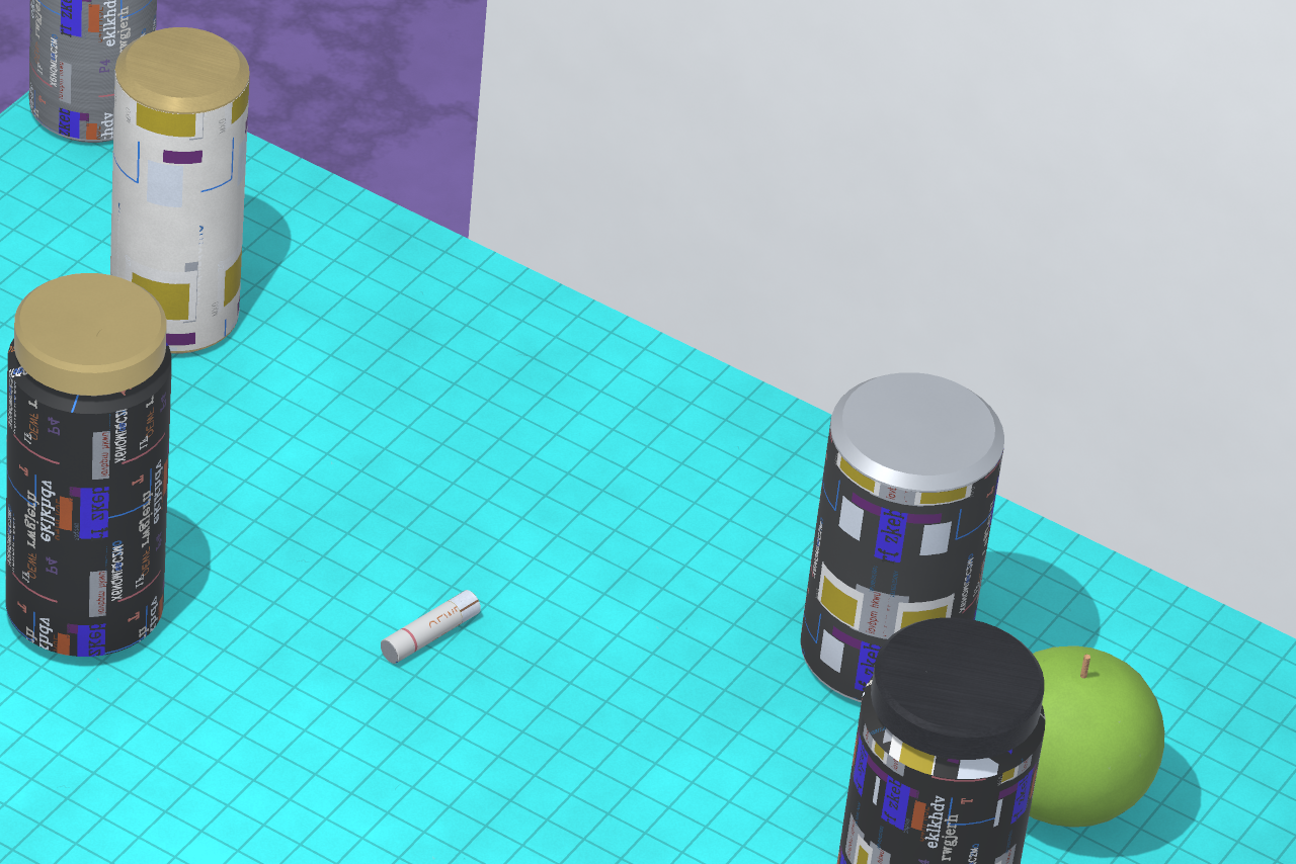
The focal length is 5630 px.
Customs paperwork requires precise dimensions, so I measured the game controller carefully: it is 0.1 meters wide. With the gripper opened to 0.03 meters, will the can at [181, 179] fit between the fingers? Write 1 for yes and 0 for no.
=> 0
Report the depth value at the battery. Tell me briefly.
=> The range from the camera to the battery is 2.18 meters.
